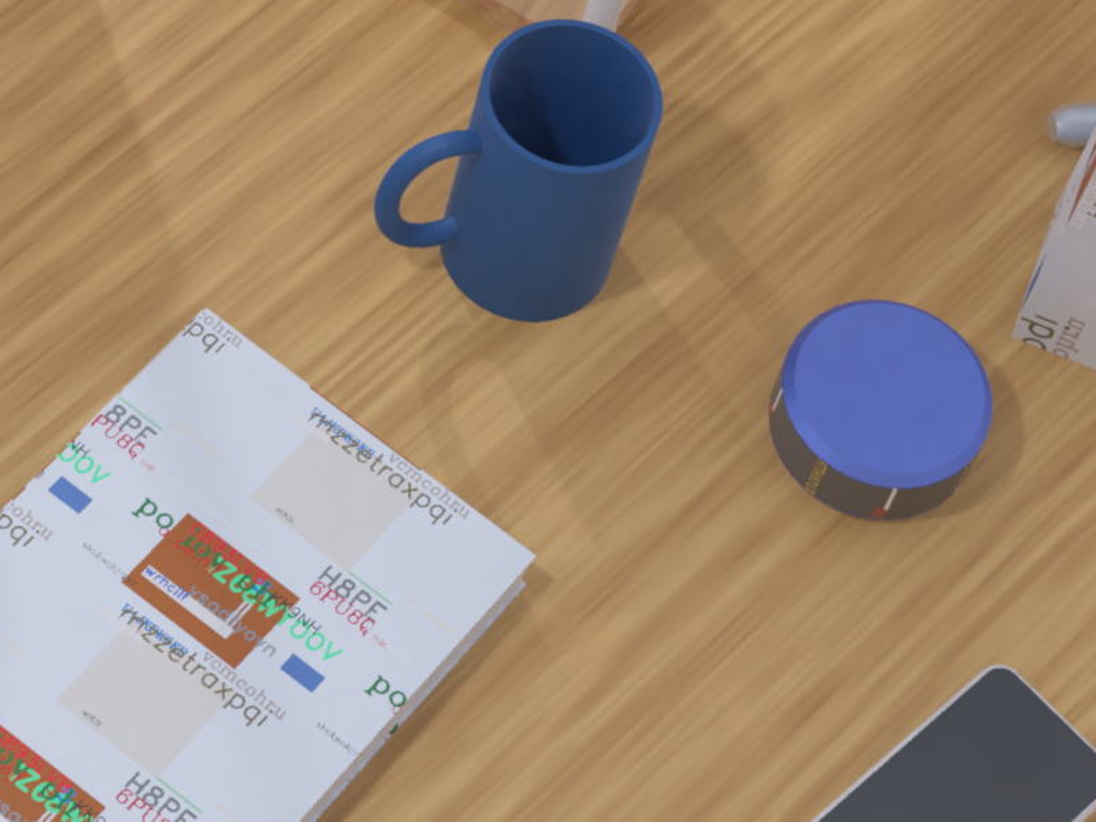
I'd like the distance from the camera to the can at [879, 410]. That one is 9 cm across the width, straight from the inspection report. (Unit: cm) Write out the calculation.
True span ≈ 9.0 cm (from the question)
Opposite edges: (783, 361), (975, 457)
Apparent span = √((975 − 783)² + (457 − 361)²) = 215 px
Focal length ≈ 4330 px
Distance = focal length × true span / apparent span = 4330 × 9.0 / 215 = 181.3 cm
